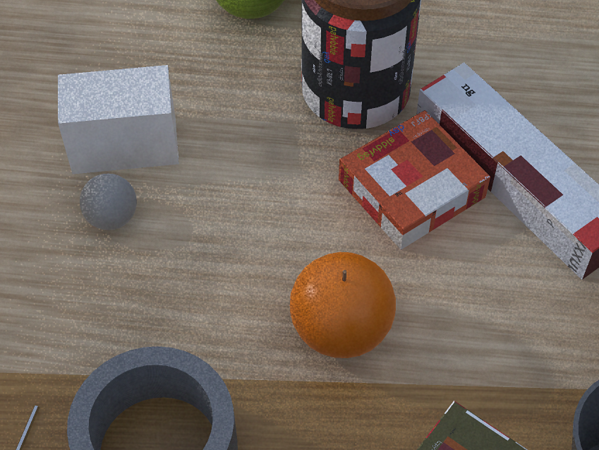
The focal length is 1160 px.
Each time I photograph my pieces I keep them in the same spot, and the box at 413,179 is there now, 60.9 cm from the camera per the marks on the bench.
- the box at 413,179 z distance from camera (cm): 60.9
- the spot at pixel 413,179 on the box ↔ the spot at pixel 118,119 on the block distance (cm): 15.7
